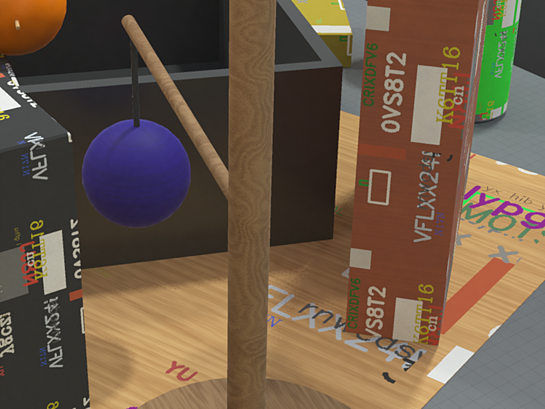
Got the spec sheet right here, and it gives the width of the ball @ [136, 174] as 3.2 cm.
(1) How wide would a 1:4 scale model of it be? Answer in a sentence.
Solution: It works out to 0.8 cm.
